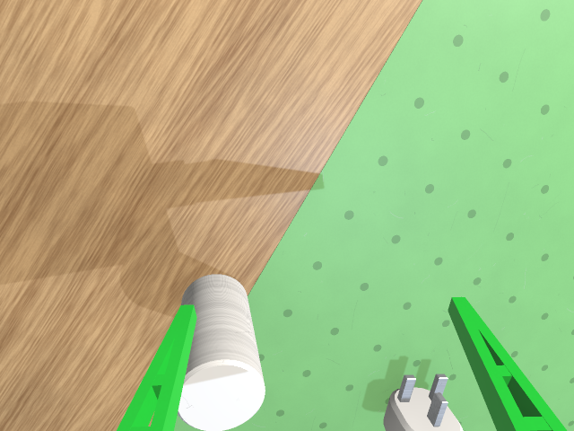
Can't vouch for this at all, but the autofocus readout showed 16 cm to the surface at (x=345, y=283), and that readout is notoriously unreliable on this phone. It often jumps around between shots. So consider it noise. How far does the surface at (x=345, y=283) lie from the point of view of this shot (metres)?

0.228

